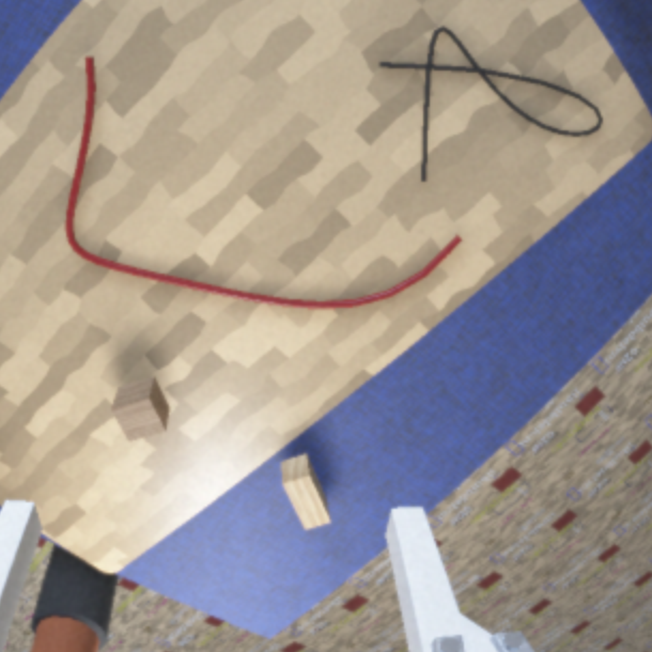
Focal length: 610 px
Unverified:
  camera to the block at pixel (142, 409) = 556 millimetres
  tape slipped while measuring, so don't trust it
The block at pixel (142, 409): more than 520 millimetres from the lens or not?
No
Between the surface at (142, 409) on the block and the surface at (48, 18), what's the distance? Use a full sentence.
The distance from the surface at (142, 409) on the block to the surface at (48, 18) is 286 millimetres.
